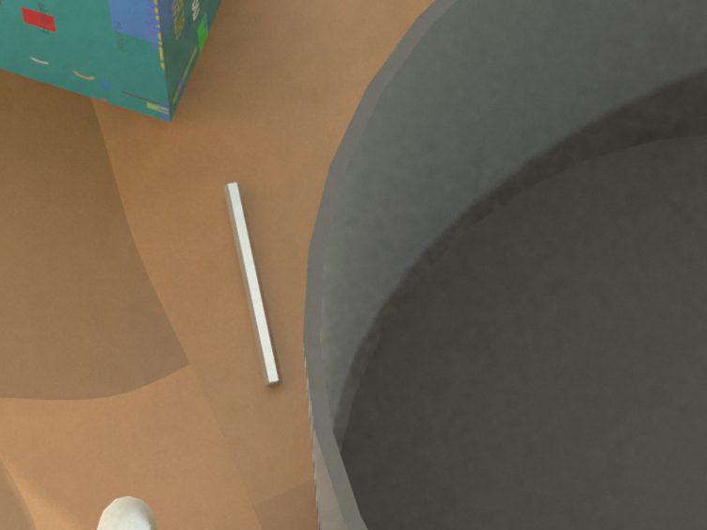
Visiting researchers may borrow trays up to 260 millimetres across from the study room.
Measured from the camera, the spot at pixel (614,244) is 597 millimetres away.
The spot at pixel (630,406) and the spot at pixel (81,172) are 137 millimetres apart.
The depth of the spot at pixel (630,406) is 581 millimetres.
